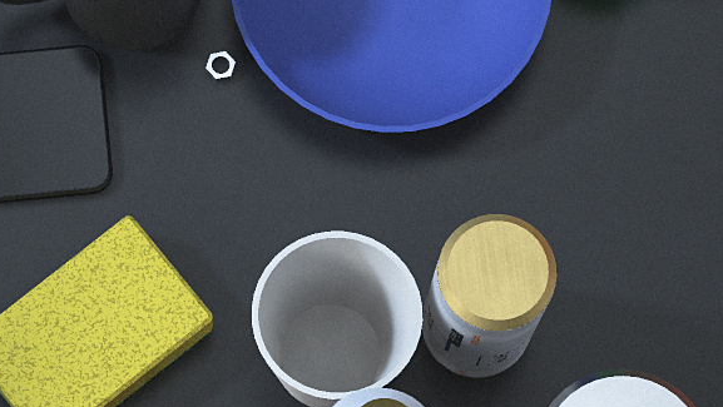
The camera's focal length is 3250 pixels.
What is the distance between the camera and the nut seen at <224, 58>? 1.59 m.
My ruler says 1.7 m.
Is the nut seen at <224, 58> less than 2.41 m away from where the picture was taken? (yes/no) Yes.
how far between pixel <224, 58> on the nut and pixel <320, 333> 0.15 m.
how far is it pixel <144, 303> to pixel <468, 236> 0.19 m.
